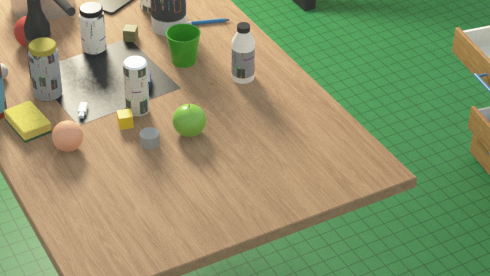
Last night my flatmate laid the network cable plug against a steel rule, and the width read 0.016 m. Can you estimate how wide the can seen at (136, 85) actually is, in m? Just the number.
0.05
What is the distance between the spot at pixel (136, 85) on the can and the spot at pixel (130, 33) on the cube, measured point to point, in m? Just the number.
0.32
